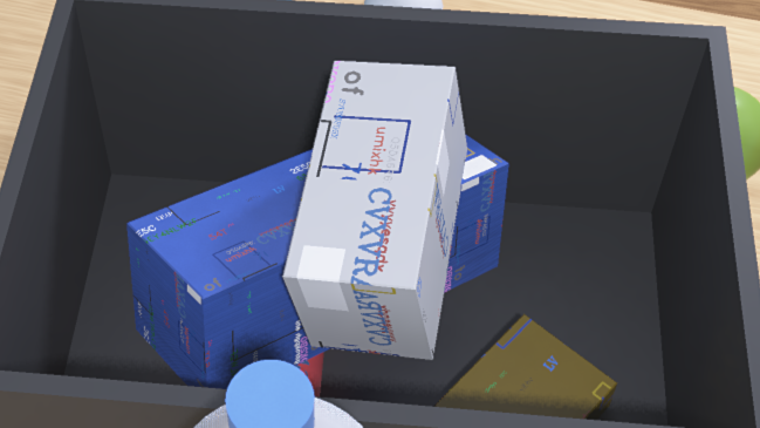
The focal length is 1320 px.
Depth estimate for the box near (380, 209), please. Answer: Approximately 62.7 centimetres.
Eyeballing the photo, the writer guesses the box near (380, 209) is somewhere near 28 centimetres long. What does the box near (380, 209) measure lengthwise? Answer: About 14.6 centimetres.
